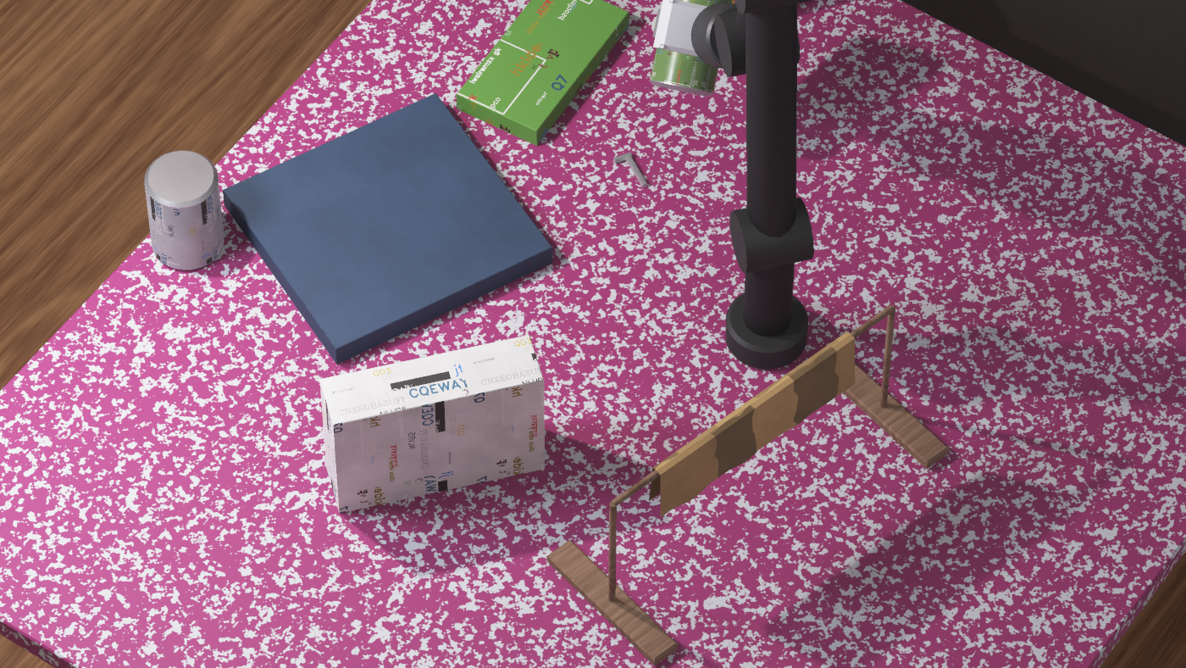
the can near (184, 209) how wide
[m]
About 0.07 m.
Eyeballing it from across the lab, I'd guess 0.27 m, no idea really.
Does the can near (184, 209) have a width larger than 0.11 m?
No.
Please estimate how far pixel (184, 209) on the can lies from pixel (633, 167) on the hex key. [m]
About 0.48 m.
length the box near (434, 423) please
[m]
About 0.22 m.
